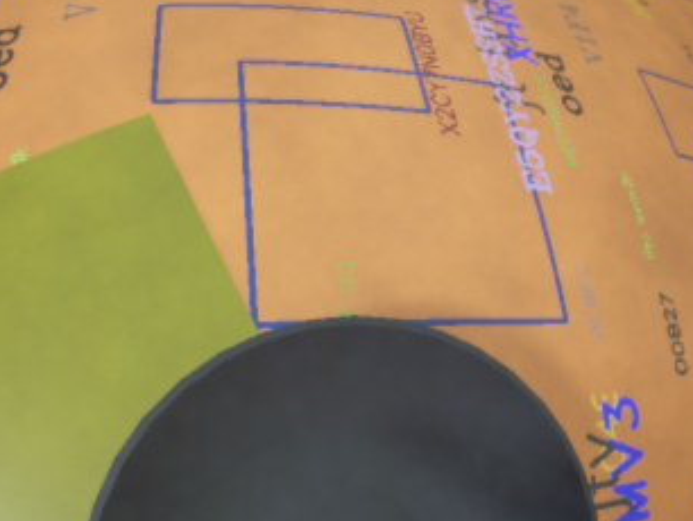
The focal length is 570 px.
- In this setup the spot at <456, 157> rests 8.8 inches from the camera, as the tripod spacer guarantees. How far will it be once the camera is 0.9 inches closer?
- That would be 7.9 inches.
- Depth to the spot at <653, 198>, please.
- It's 9.8 inches away.
